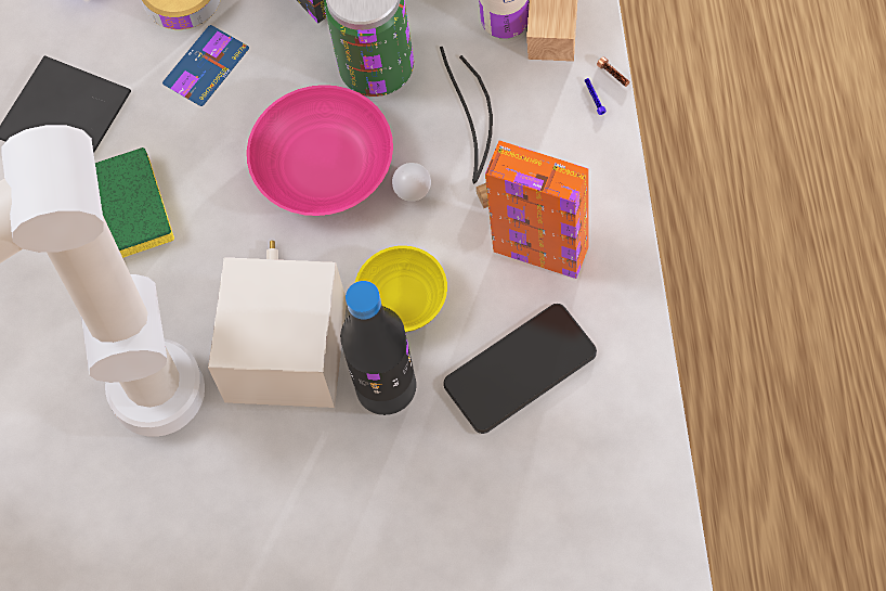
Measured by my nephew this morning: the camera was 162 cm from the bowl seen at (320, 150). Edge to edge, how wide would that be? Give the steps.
Distance: about 162.0 cm (from the question)
Edge pixels: (247, 150), (392, 150)
Size in the image = 392 - 247 = 145 px
Focal length: about 2010 px
True size = distance * size in the image / focal length = 162.0 * 145 / 2010 = 11.7 cm
